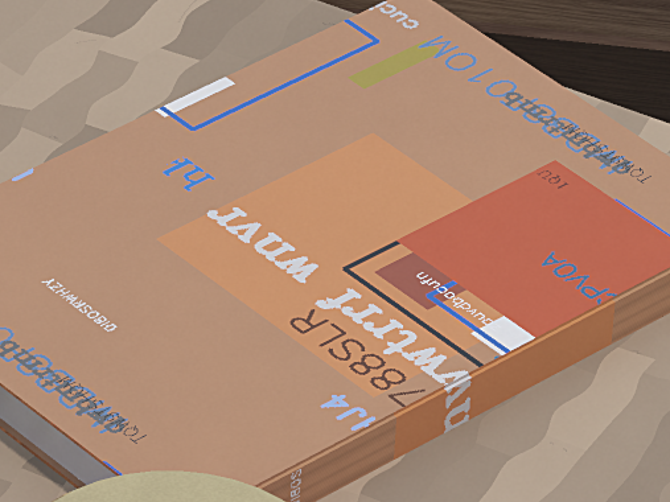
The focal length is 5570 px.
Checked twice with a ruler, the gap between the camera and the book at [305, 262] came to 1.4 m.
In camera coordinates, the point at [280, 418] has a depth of 1.3 m.
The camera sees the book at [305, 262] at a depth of 1.4 m.
